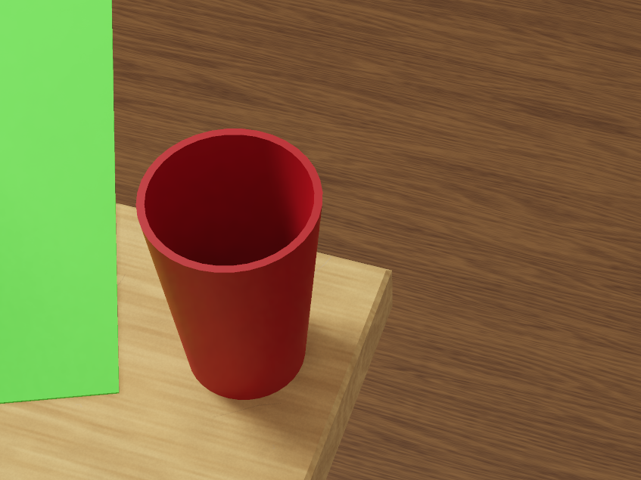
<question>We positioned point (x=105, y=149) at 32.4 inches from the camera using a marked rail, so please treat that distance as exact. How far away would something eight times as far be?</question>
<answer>259.2 inches.</answer>
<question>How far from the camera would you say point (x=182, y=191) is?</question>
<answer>Roughly 27.9 inches.</answer>
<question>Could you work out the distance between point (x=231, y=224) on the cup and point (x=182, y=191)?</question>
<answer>Roughly 1.2 inches.</answer>
